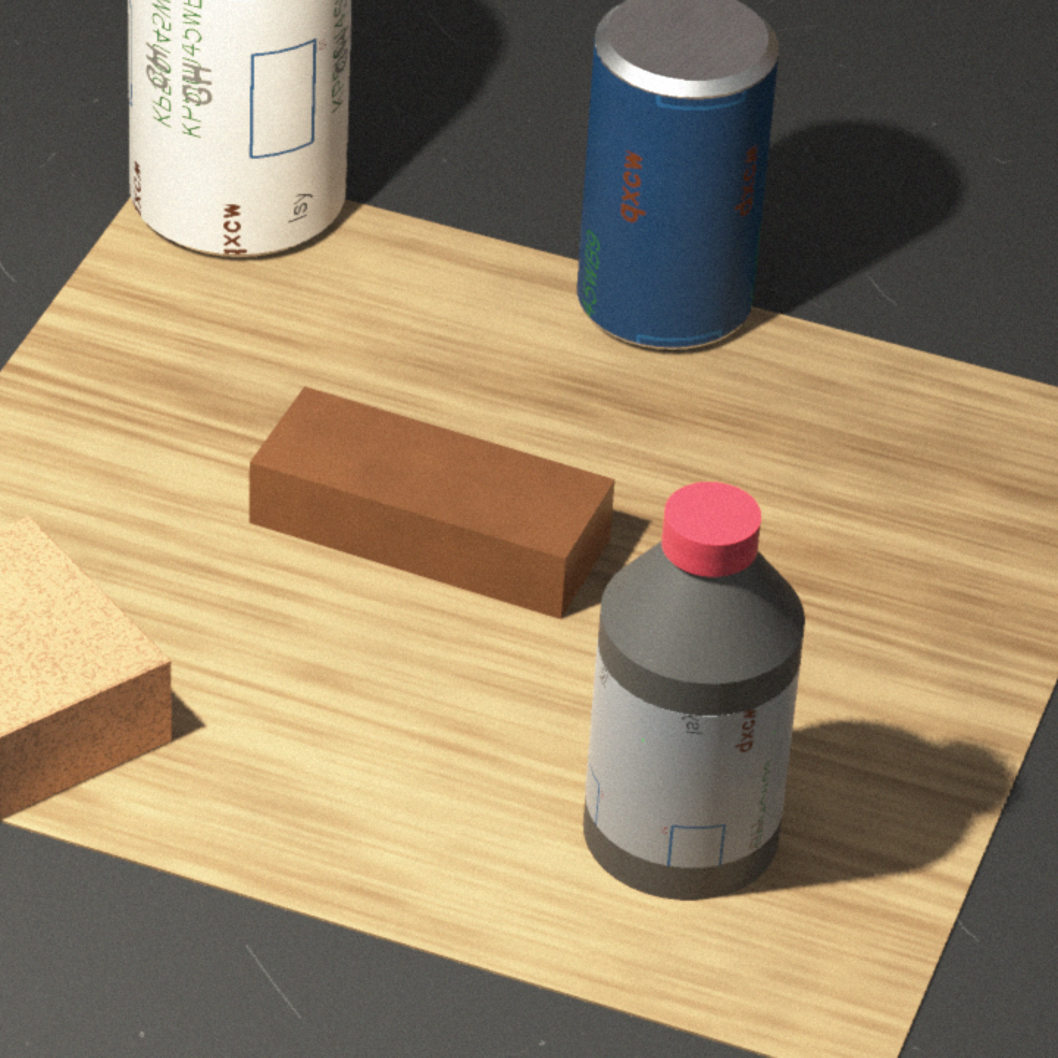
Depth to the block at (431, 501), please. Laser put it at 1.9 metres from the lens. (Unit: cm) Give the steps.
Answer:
Depth = 190.0 cm (from the question)
So the depth is 190.0 cm.
